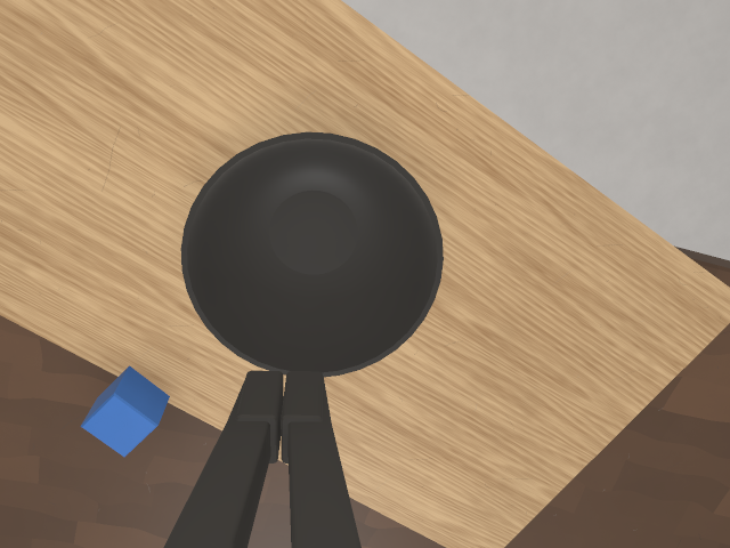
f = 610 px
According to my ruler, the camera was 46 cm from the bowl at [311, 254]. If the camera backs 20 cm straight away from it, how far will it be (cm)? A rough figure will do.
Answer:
66 cm
